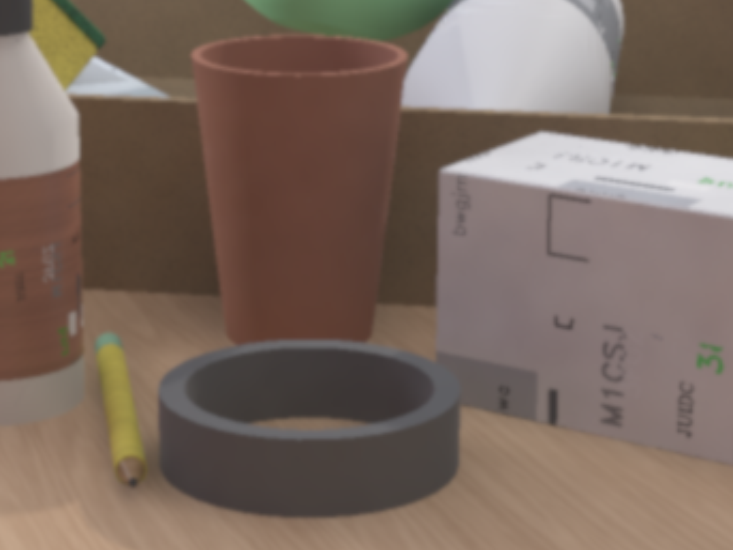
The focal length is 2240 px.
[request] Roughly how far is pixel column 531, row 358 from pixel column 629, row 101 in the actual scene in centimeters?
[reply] 49.7 centimeters
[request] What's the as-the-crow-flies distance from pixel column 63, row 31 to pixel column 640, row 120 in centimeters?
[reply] 30.9 centimeters
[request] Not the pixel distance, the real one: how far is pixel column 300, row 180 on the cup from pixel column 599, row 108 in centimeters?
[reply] 21.2 centimeters
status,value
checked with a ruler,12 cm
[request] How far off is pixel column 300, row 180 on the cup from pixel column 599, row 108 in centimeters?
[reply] 12 centimeters
